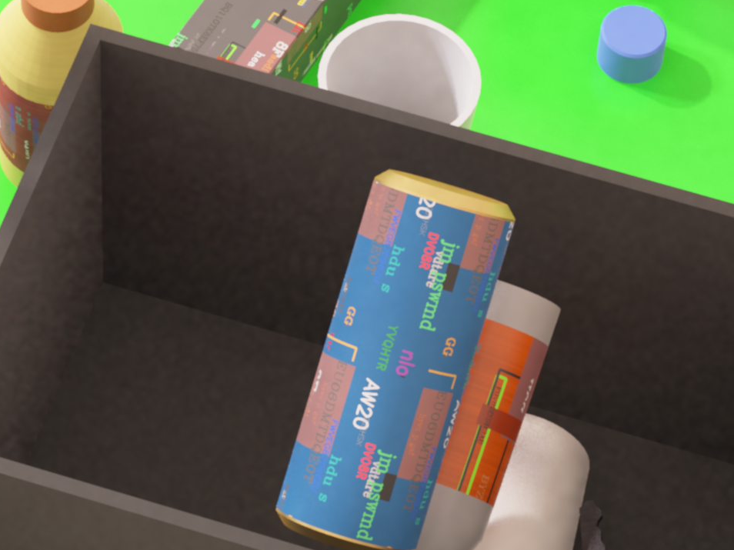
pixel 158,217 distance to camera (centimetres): 163
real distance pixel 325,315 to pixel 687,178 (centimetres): 18
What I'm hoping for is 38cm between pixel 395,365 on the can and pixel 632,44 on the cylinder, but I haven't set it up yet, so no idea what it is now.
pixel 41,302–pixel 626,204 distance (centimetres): 23
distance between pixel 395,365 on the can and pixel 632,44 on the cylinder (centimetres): 35
